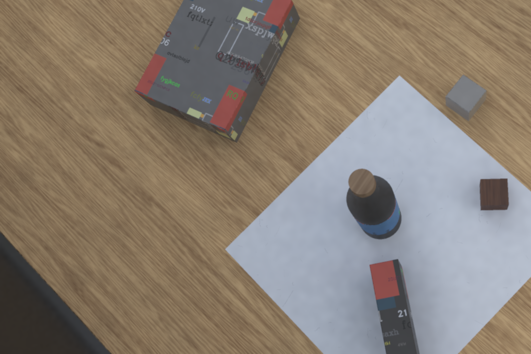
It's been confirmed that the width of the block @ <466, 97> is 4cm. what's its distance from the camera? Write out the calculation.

True span: about 4.0 cm, as given
Edges: (452, 88), (479, 107)
Apparent span = sqrt((479 - 452)^2 + (107 - 88)^2) = 33 px
Focal length: about 770 px
Depth = focal length * true span / apparent span = 770 * 4.0 / 33 = 93.3 cm
